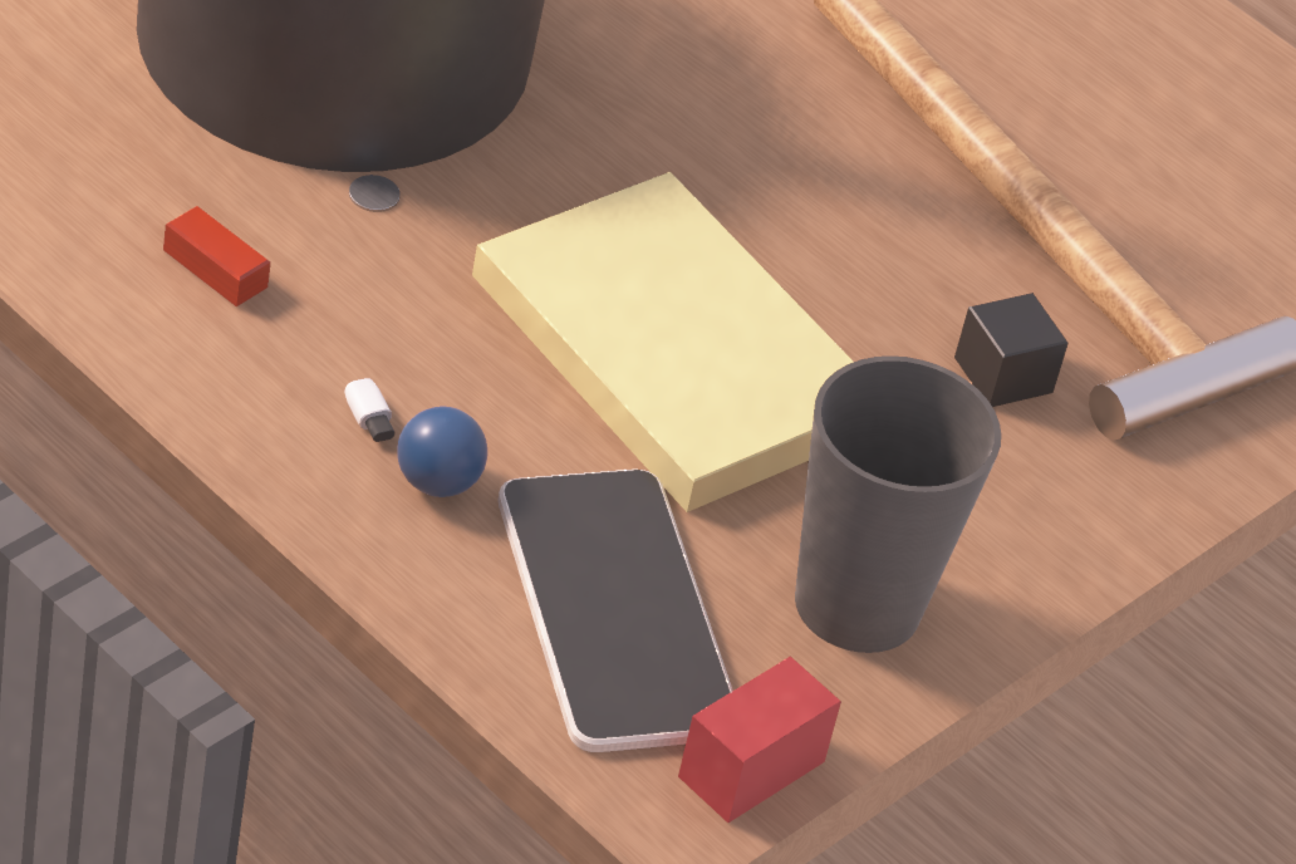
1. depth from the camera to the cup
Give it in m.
1.81m
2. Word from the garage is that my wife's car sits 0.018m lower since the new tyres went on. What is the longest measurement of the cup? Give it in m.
0.13m
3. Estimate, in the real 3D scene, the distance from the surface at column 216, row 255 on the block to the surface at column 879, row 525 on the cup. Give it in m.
0.35m
